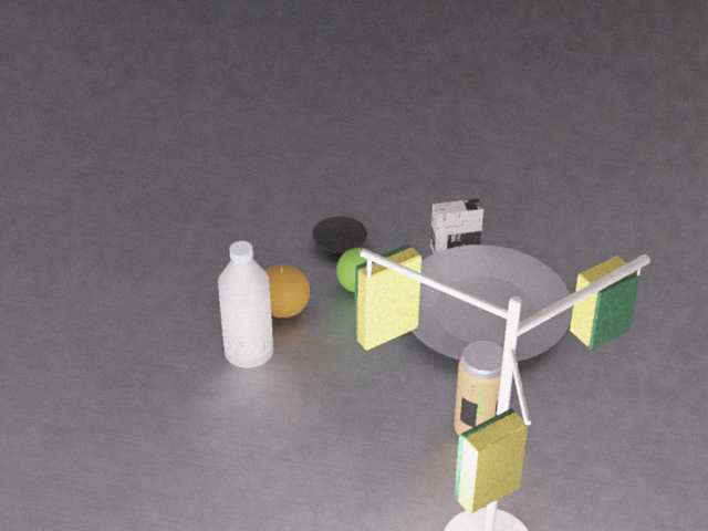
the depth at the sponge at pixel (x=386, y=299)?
~1.4 meters.
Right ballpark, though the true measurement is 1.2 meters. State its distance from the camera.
1.2 meters.
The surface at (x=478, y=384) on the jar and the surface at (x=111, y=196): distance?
~0.6 meters.
